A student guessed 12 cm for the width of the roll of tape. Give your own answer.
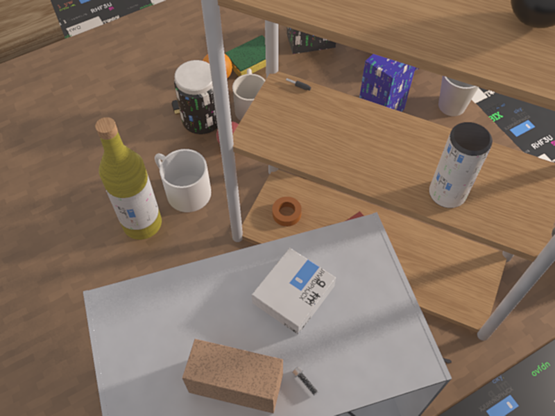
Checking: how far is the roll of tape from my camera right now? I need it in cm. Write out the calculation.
Physical span ≈ 5.4 cm
Opposite edges: (272, 211), (301, 211)
Apparent span = 301 - 272 = 29 px
Focal length ≈ 630 px
Distance from the camera = focal length * physical span / apparent span = 630 * 5.4 / 29 = 117.3 cm
